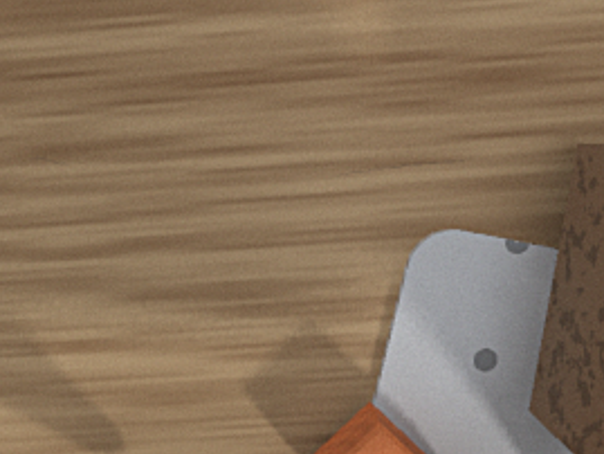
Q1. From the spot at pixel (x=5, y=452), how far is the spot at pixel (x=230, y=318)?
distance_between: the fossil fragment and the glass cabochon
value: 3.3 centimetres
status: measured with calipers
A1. 6 centimetres.

